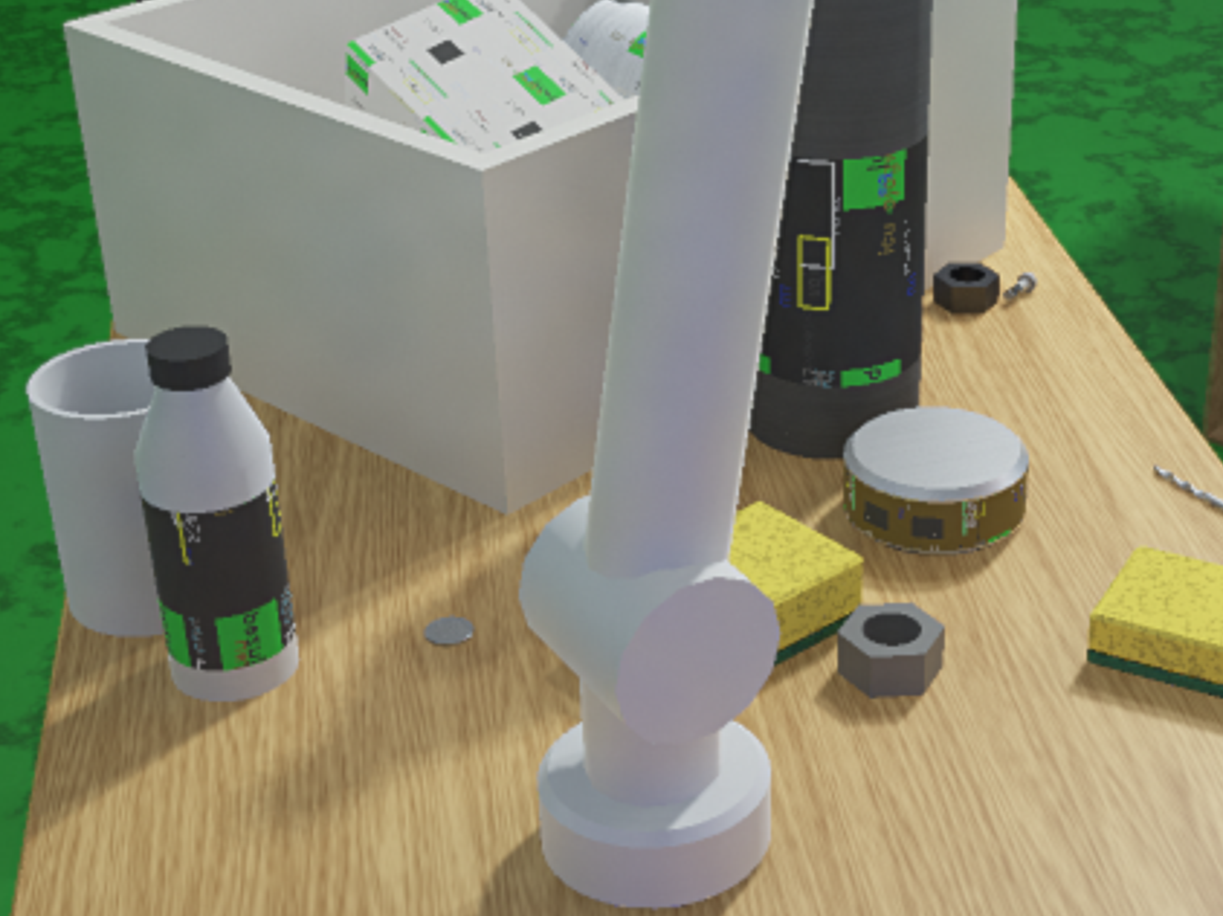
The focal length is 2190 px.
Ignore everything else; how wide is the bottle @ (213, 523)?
50 millimeters.
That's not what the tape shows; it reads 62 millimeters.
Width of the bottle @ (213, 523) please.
62 millimeters.
